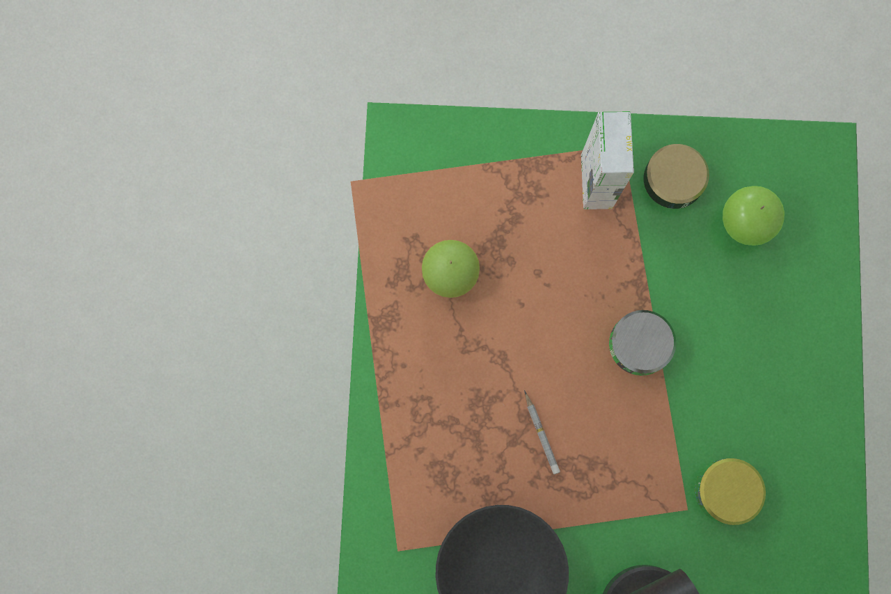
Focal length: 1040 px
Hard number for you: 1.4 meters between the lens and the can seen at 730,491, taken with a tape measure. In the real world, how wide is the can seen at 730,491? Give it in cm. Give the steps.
Depth = 140.0 cm (as stated)
Opposite edges: (695, 491), (765, 491)
Size in the image = 765 - 695 = 70 px
Actual size = depth · size in the image / focal length = 140.0 · 70 / 1040 = 9.4 cm
